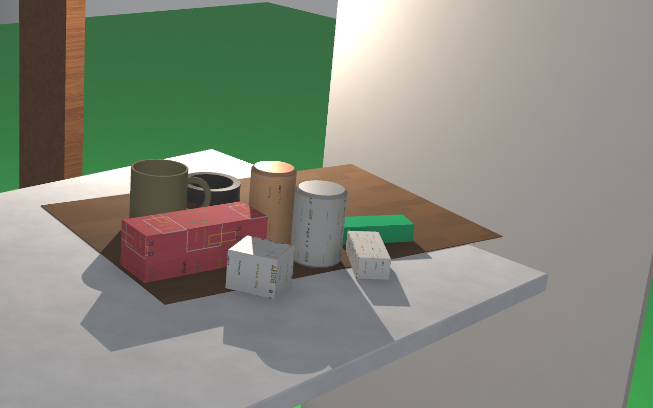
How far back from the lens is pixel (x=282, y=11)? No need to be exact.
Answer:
7.6 metres
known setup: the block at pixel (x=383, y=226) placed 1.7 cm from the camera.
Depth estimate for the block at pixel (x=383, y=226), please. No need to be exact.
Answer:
I think there's been a mix-up: it looks like 1.7 metres, not 1.7 cm.
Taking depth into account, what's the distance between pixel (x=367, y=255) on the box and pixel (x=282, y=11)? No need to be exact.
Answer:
6.2 metres
